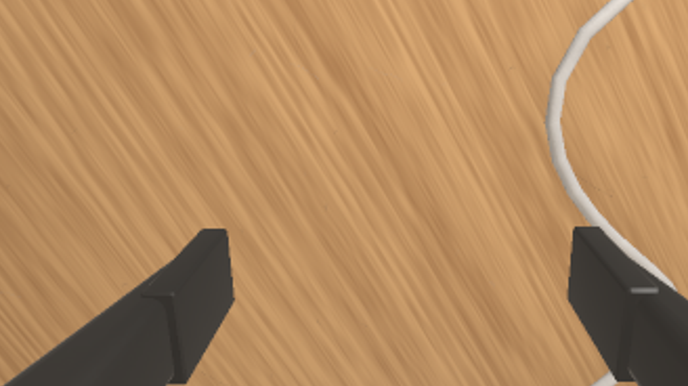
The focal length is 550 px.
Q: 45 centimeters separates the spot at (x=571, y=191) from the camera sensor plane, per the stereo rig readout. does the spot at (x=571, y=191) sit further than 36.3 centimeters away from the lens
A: Yes.
